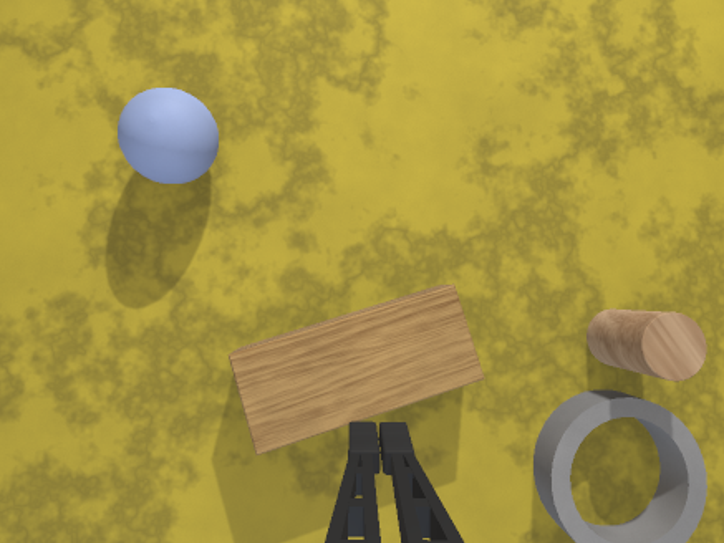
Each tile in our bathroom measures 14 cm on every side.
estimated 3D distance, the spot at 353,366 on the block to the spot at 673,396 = 22.7 cm.
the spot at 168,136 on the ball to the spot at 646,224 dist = 32 cm.
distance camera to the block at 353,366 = 26.1 cm.
